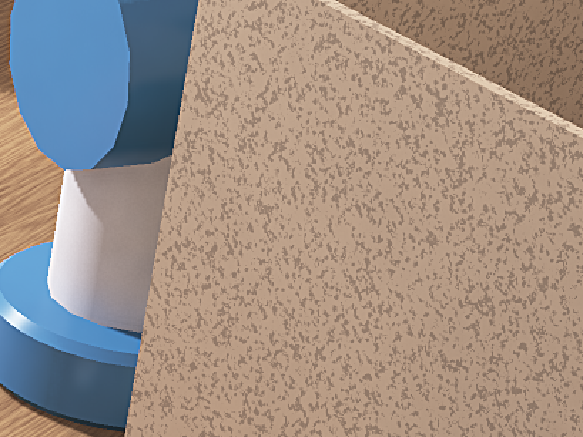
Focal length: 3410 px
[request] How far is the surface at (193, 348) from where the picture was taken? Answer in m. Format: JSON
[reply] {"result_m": 1.29}
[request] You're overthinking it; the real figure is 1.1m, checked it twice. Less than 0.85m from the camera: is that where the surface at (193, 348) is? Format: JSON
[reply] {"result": false}
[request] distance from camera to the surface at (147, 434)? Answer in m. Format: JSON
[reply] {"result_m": 1.12}
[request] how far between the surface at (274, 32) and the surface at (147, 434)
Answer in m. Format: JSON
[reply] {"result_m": 0.15}
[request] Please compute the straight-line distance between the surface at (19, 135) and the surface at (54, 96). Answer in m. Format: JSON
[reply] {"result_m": 0.25}
